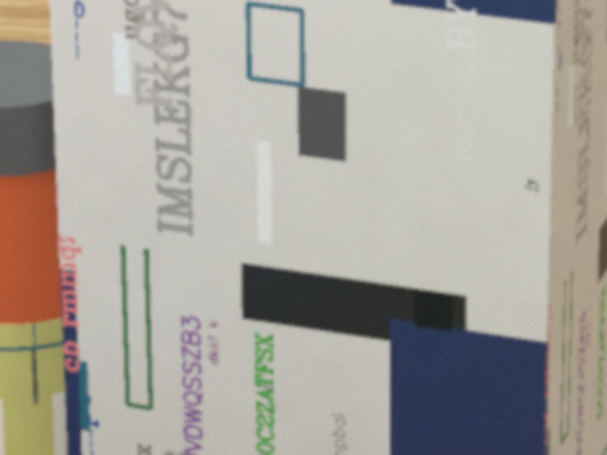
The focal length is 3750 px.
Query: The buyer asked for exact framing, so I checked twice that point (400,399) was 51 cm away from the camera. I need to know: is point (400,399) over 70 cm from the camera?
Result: No
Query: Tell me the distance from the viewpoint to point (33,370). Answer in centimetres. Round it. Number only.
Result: 64
